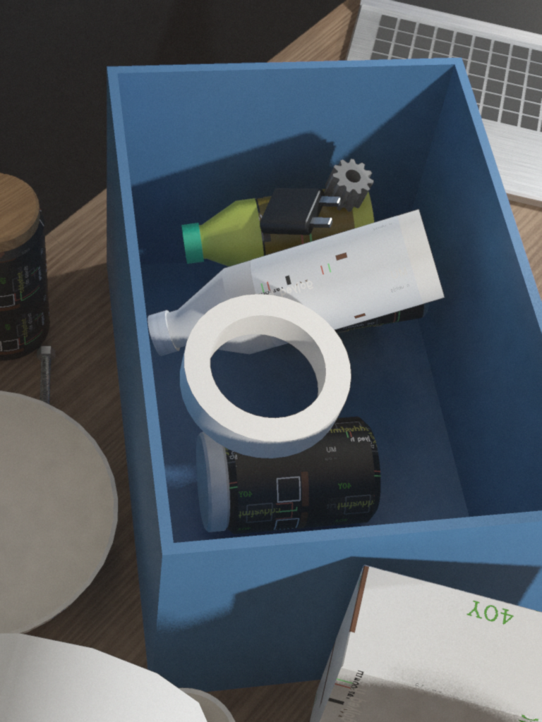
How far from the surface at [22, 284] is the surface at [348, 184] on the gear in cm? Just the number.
25.1
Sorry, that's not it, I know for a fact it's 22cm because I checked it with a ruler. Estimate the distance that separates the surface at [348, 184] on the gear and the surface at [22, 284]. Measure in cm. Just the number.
22
